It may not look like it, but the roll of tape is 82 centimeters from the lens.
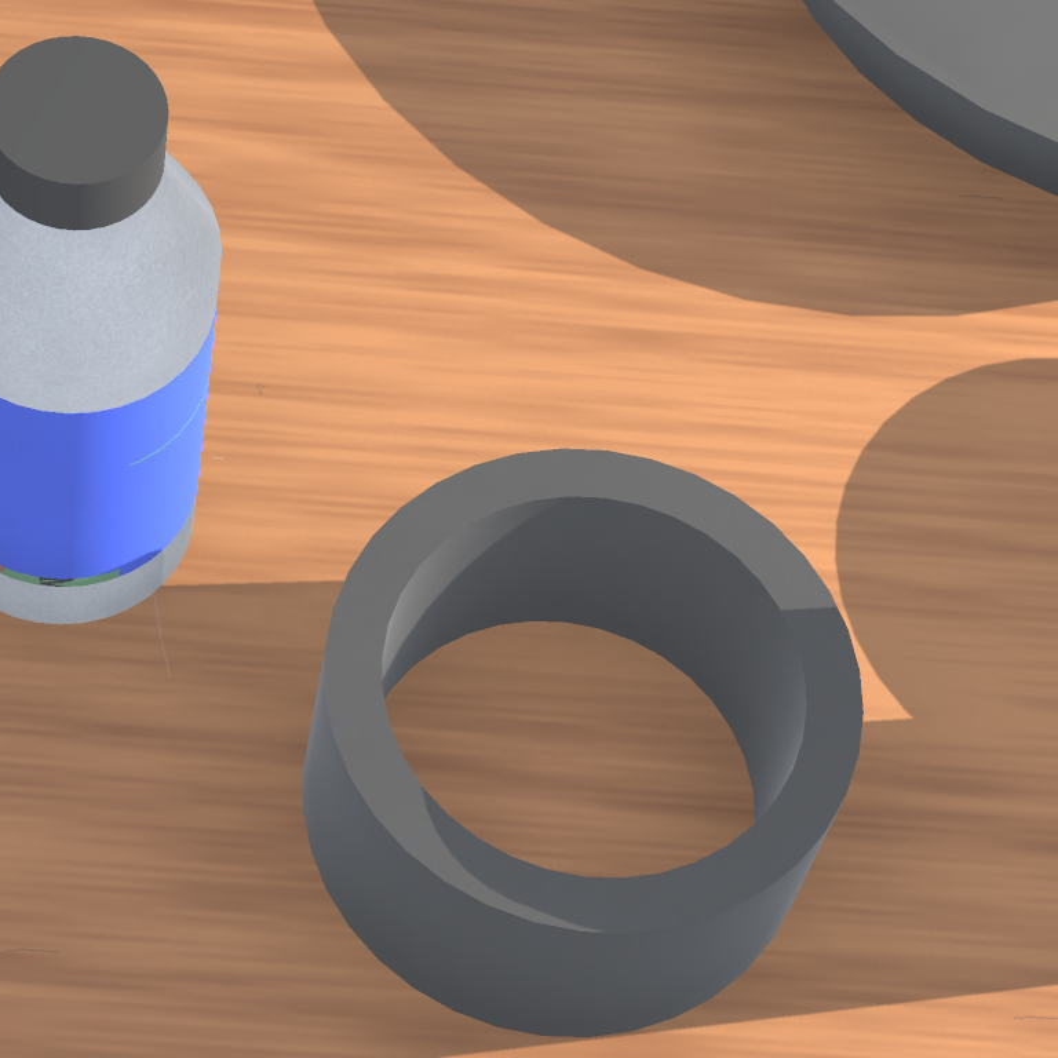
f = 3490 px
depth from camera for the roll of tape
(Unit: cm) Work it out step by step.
Distance from the camera = 82.0 cm, as given
So the depth is 82.0 cm.
